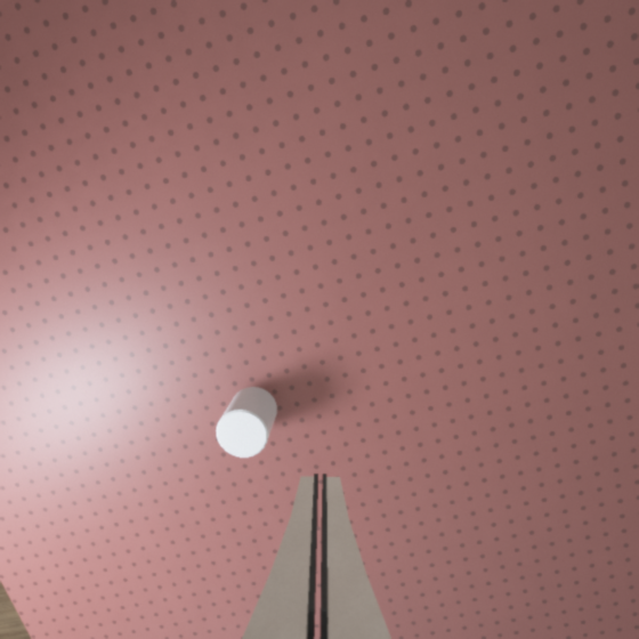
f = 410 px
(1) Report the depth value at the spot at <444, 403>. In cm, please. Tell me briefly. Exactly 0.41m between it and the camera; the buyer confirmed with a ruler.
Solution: The depth is 41 cm.
